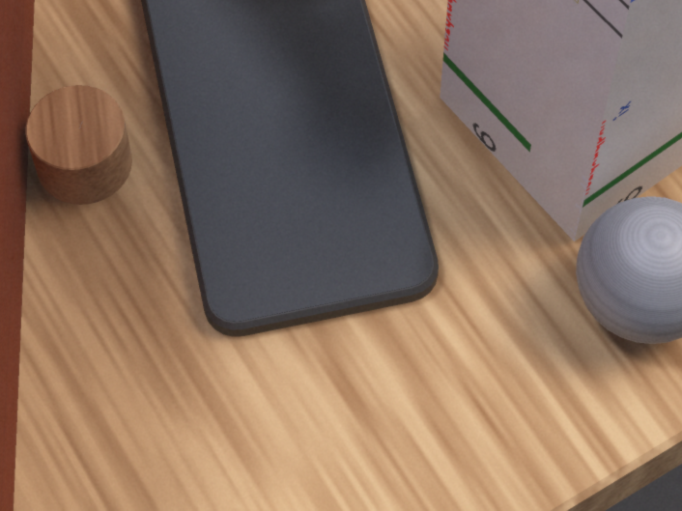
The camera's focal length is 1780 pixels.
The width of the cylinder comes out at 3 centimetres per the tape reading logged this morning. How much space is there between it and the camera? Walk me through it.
Actual size ≈ 3.0 cm, as given
Endpoints: (31, 155), (126, 134)
Size in pixels = √((126 − 31)² + (155 − 134)²) = 97 px
Depth = focal length × actual size ÷ size in pixels = 1780 × 3.0 ÷ 97 = 55.1 cm
